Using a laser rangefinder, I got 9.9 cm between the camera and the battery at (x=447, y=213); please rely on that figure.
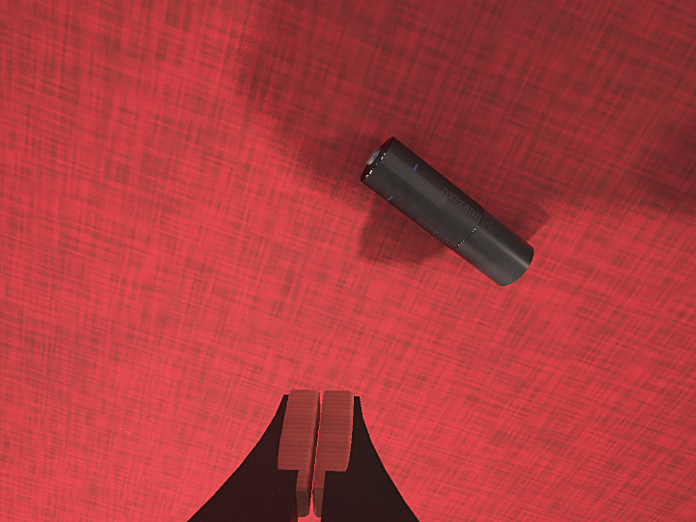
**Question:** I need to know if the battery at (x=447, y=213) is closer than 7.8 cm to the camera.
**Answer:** Nope.

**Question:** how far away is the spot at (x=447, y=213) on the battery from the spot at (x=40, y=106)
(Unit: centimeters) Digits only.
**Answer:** 8.9

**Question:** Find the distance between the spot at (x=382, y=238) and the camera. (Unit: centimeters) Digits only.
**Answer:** 11.4

